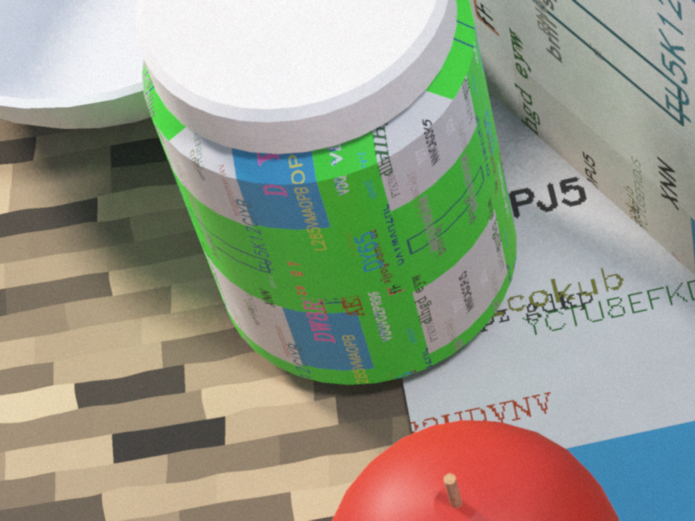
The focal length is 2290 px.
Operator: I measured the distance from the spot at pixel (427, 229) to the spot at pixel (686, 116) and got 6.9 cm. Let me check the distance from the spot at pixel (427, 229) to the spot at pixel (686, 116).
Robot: 6.9 cm
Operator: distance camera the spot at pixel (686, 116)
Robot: The depth is 55.6 cm.
